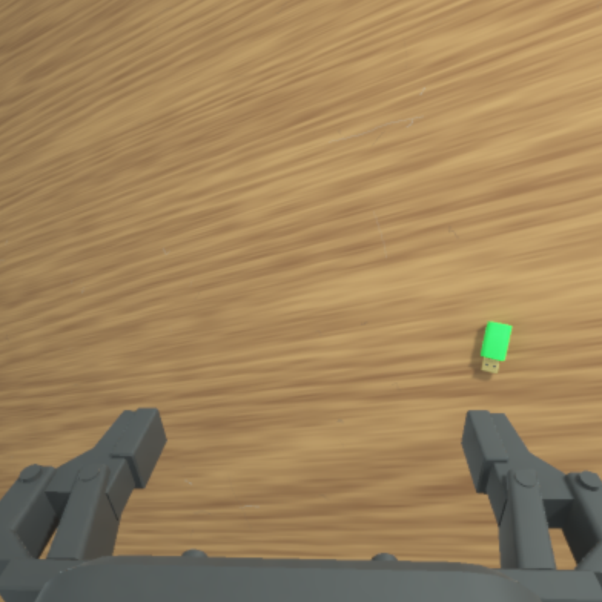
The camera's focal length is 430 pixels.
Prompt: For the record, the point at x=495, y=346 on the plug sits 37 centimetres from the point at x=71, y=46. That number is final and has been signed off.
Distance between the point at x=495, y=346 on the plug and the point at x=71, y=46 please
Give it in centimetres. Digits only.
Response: 37

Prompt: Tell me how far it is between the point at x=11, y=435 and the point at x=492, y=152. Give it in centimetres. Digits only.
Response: 35.5

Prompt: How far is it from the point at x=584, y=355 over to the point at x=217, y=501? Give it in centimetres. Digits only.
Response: 19.4

